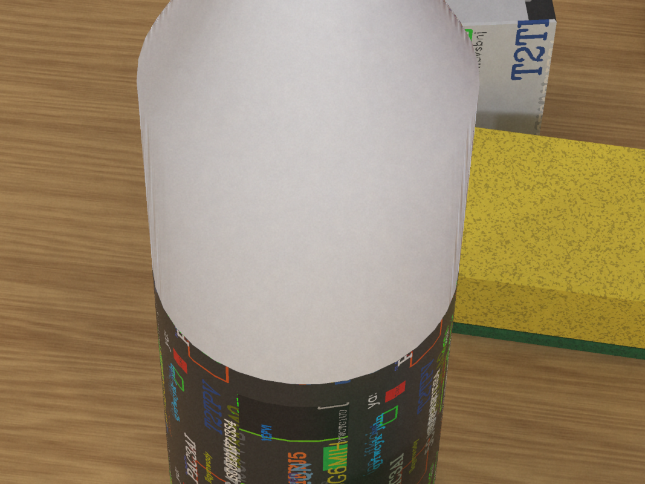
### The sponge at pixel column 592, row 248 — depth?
72.5 centimeters

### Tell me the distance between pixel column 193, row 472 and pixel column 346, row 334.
10.4 centimeters

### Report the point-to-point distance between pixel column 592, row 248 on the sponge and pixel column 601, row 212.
1.8 centimeters

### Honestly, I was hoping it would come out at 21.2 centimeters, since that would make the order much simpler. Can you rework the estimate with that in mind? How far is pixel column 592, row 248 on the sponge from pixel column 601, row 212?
1.8 centimeters

